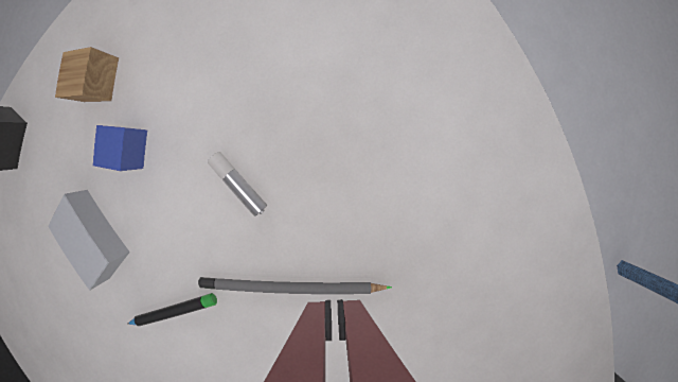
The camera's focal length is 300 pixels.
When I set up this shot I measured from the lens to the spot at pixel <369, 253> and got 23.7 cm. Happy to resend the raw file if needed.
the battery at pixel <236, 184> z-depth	21.7 cm.
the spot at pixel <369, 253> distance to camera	23.7 cm.
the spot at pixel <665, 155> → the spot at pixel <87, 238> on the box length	242.5 cm.
